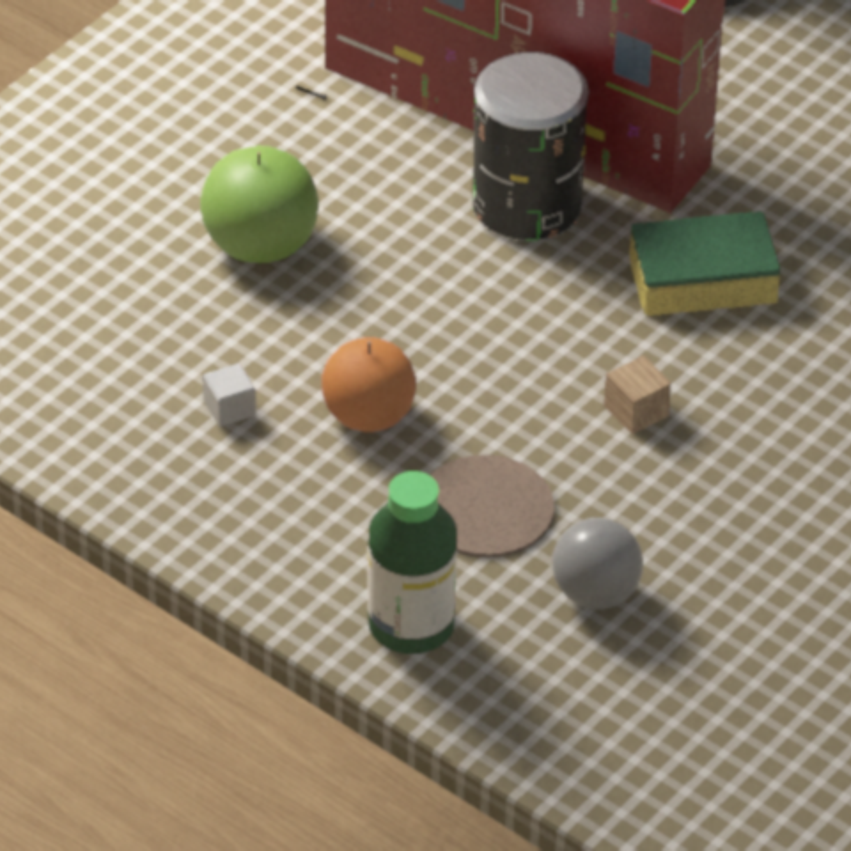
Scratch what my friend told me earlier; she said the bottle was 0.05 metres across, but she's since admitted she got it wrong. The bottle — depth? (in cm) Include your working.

Actual size ~ 5.3 cm
Opposite edges: (370, 561), (457, 564)
Apparent size = sqrt((457 - 370)**2 + (564 - 561)**2) = 87 px
Focal length ~ 4780 px
Distance from the camera = focal length * actual size / apparent size = 4780 * 5.3 / 87 = 291.2 cm
